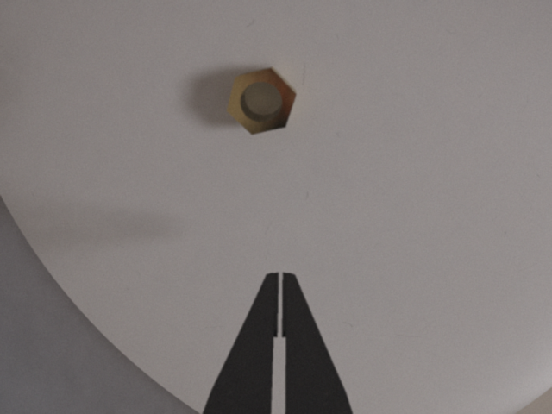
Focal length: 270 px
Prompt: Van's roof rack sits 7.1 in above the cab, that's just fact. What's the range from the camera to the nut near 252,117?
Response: The camera is 3.3 in from the nut near 252,117.

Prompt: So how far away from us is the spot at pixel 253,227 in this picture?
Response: It's roughly 4.6 in from the lens.

